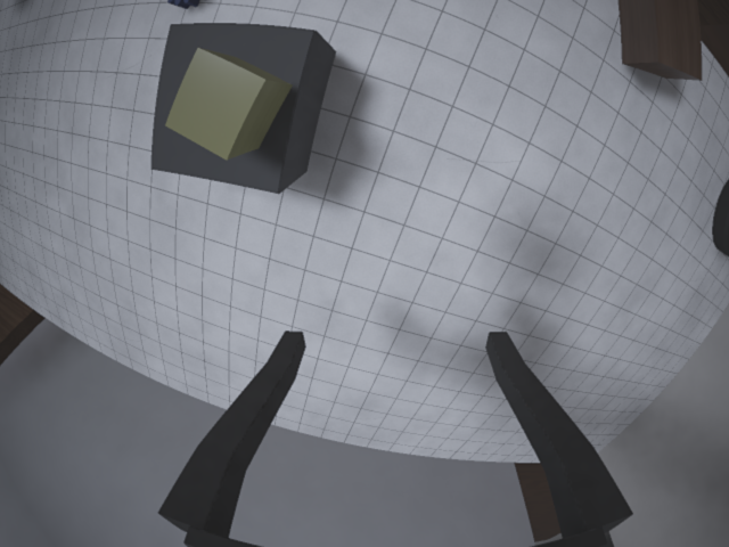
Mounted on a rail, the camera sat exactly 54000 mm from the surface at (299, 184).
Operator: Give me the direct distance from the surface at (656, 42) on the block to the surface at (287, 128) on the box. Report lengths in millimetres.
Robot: 211 mm
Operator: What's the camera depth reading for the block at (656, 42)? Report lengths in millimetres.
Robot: 90 mm
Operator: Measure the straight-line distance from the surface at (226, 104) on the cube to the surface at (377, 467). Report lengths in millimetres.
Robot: 581 mm
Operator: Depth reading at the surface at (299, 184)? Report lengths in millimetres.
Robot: Roughly 191 mm. The 54000 mm figure must have the wrong number or unit.
